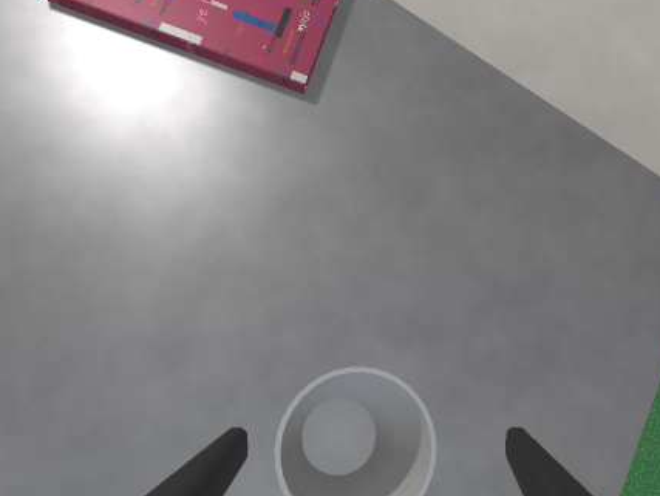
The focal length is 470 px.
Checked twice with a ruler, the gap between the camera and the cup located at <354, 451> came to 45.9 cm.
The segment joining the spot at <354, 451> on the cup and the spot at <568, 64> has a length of 69.2 cm.
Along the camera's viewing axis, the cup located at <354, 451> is 45.9 cm out.
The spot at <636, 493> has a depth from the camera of 162.6 cm.
